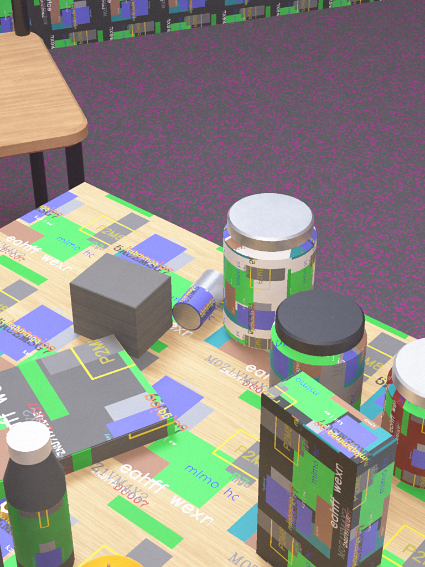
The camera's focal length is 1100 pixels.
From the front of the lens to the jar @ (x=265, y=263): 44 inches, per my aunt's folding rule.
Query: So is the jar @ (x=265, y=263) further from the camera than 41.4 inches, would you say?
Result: Yes
